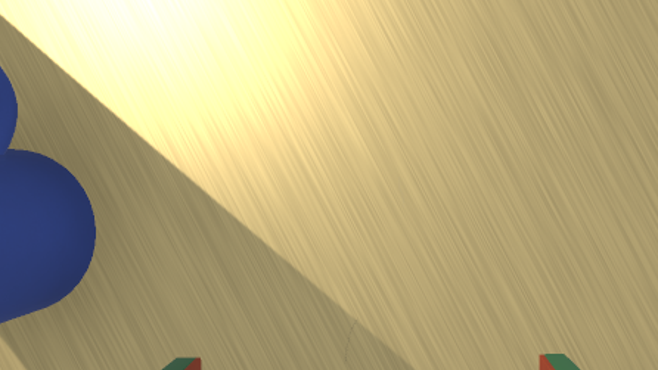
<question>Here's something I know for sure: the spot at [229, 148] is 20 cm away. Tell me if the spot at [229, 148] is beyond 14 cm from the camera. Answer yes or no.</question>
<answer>Yes.</answer>
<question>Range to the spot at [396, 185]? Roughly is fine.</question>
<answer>19 cm.</answer>
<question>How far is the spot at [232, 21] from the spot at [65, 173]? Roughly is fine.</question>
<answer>8 cm.</answer>
